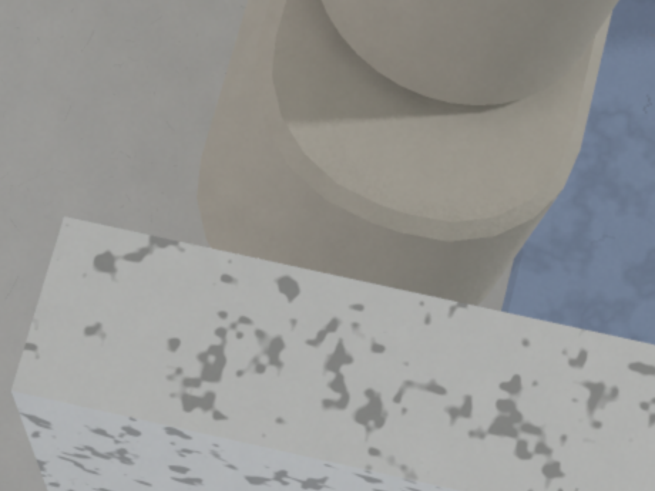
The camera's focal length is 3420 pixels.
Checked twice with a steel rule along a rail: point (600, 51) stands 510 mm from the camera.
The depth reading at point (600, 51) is 510 mm.
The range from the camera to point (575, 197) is 756 mm.
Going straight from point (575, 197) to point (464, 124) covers 262 mm.
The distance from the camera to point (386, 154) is 492 mm.
